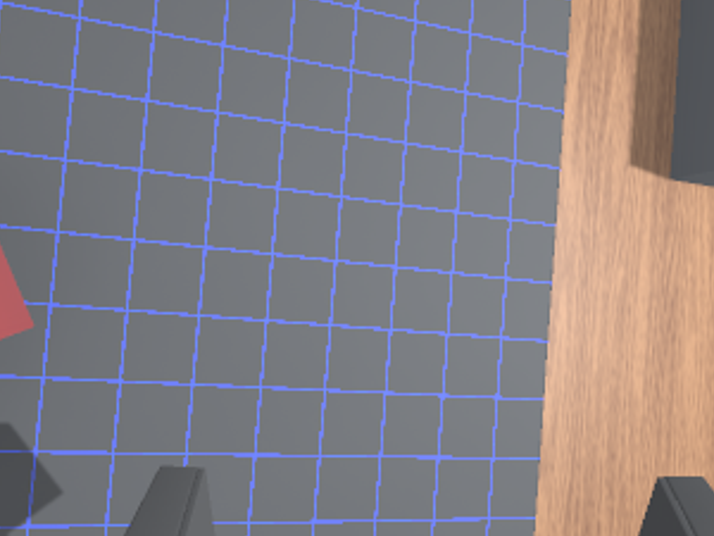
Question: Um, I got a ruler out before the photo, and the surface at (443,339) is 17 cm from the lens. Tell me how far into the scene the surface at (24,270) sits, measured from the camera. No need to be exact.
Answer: around 14 cm

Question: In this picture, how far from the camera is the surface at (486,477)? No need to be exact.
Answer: around 17 cm

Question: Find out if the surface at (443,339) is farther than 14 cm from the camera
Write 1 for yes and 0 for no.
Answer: 1

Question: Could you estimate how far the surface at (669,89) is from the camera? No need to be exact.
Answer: around 107 cm

